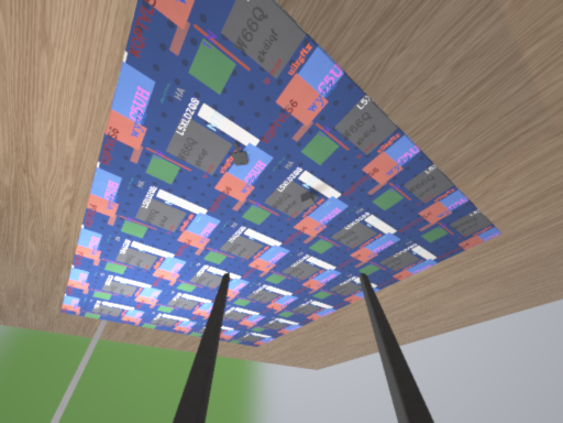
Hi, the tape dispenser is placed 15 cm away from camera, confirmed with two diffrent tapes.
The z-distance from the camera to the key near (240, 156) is 41 cm.
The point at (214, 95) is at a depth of 34 cm.
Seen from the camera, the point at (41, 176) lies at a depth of 141 cm.
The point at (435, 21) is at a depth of 94 cm.
